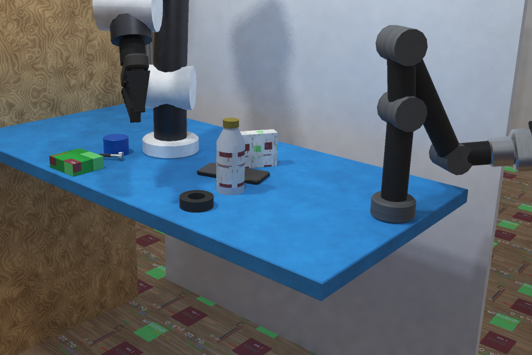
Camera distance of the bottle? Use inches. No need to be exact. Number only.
45
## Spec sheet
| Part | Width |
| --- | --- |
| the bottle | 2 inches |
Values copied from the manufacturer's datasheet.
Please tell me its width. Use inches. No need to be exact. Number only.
2
